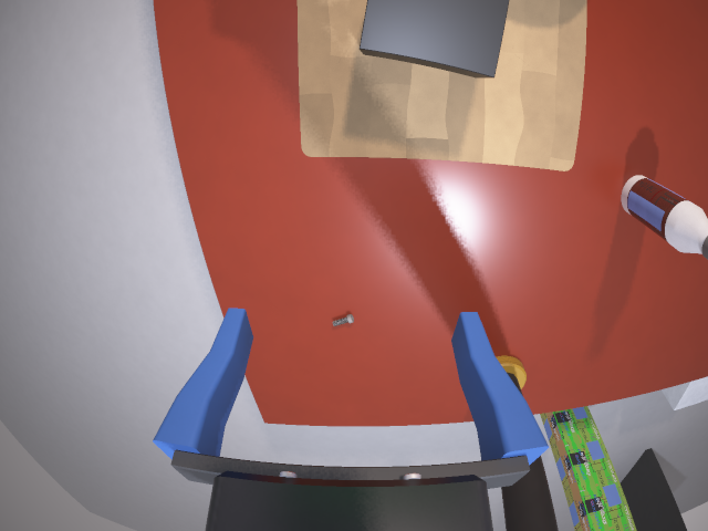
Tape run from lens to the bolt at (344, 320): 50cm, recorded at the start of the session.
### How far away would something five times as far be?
That comes to 250cm.

